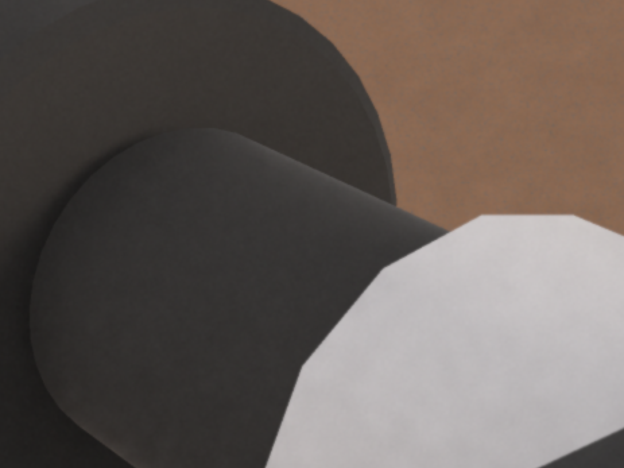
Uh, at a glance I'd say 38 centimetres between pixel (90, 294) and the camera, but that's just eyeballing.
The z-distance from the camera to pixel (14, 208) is 29.1 centimetres.
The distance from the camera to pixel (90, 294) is 28.1 centimetres.
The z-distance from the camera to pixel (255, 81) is 30.7 centimetres.
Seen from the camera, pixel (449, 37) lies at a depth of 244 centimetres.
